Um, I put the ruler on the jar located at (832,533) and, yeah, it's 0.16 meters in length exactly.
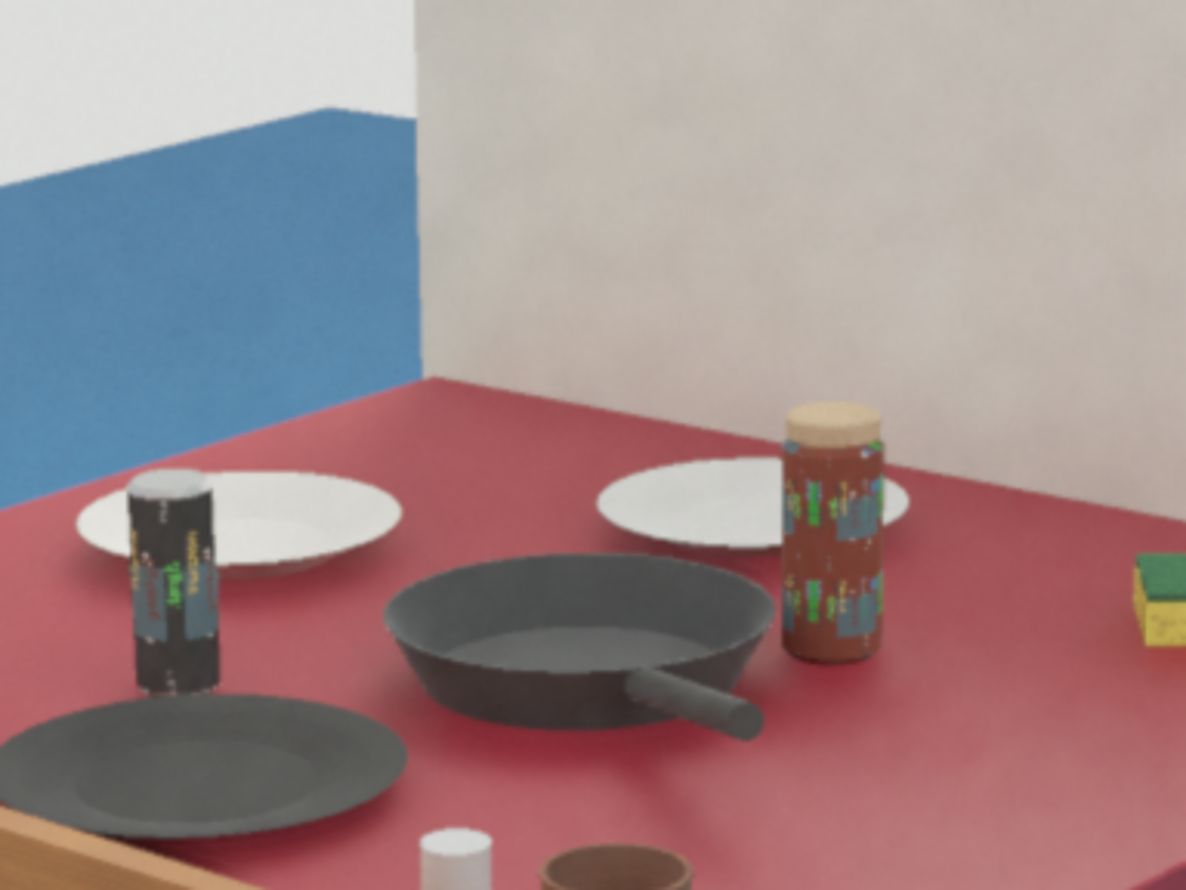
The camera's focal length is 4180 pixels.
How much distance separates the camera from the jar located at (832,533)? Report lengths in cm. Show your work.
Real span = 16.0 cm, as given
Endpoints: (833, 403), (833, 662)
Span in the image = 662 - 403 = 259 px
Distance from the camera = focal length * real span / span in the image = 4180 * 16.0 / 259 = 258.2 cm
